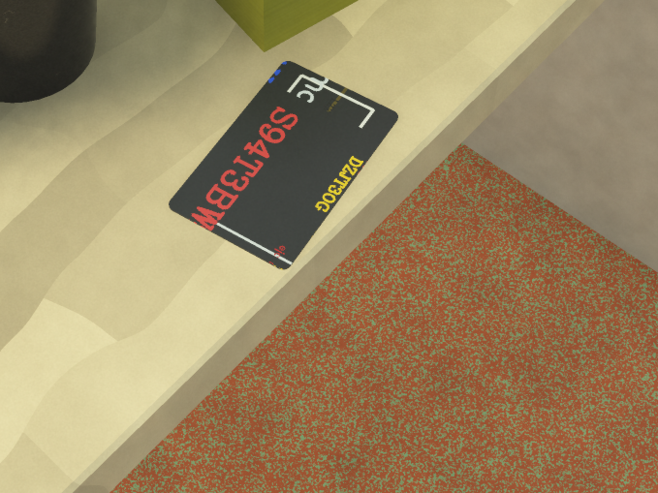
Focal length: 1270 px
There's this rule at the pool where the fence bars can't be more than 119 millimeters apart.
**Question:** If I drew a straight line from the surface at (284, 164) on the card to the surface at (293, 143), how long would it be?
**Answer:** Just about 10 millimeters.

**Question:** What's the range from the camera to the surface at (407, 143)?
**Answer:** It's roughly 499 millimeters from the lens.

